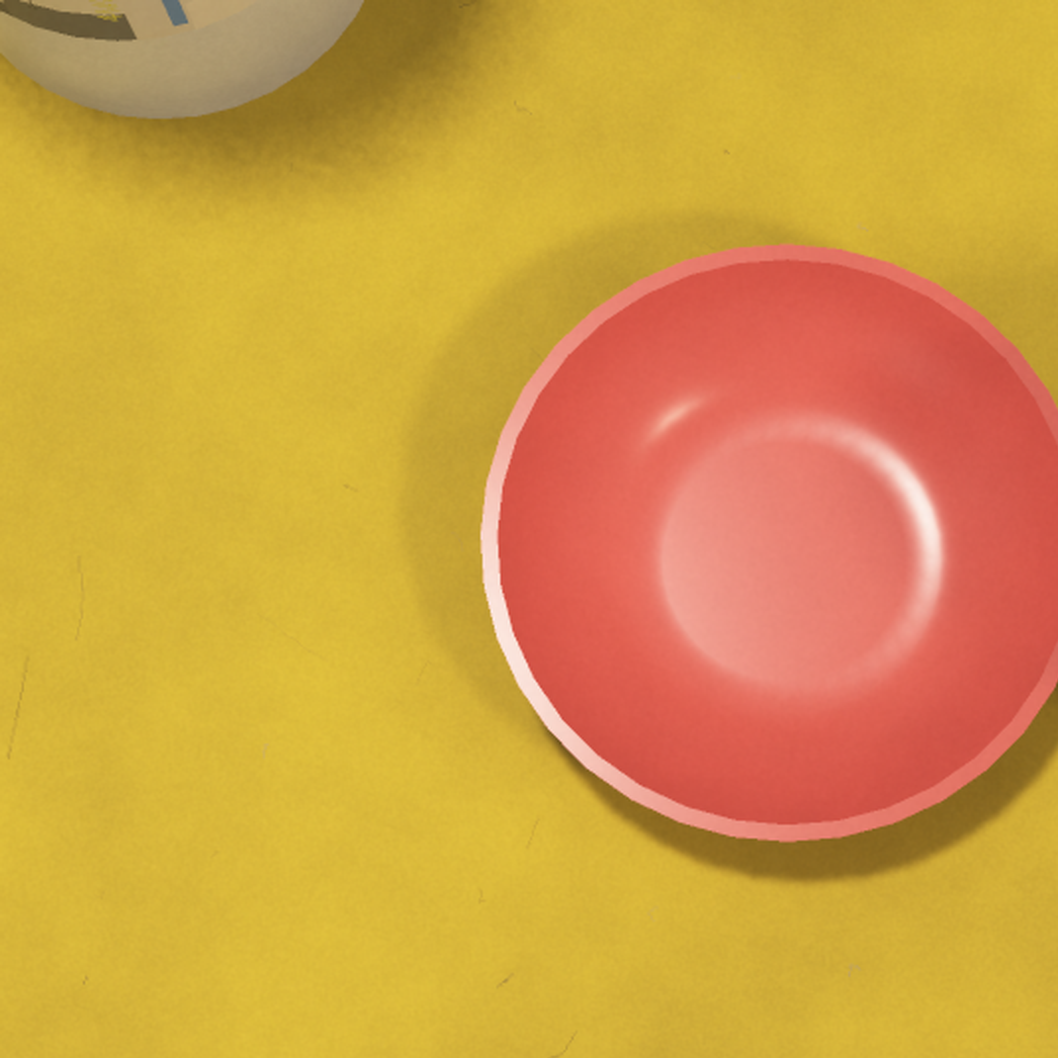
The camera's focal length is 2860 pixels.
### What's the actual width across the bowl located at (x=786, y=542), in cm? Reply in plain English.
I'd put it at 11.1 cm.

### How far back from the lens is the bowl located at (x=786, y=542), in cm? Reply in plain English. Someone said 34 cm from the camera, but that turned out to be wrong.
Around 54.4 cm.

